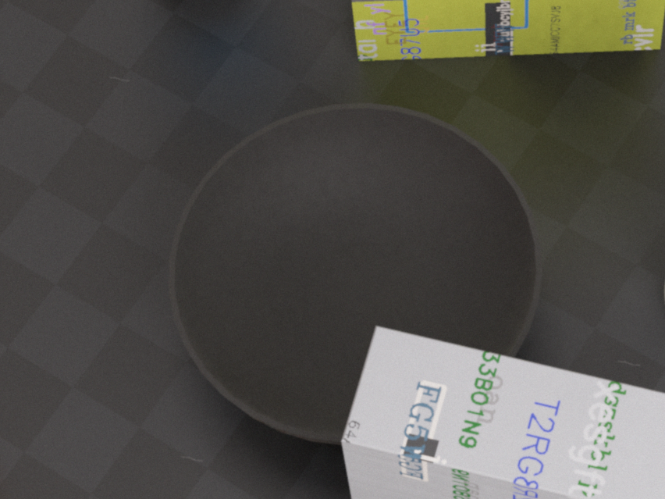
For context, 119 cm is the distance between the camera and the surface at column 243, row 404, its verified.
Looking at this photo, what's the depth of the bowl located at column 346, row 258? The depth of the bowl located at column 346, row 258 is 128 cm.
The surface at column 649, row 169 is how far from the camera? In camera coordinates, the surface at column 649, row 169 has a depth of 130 cm.
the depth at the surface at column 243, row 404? The surface at column 243, row 404 is at a depth of 119 cm.
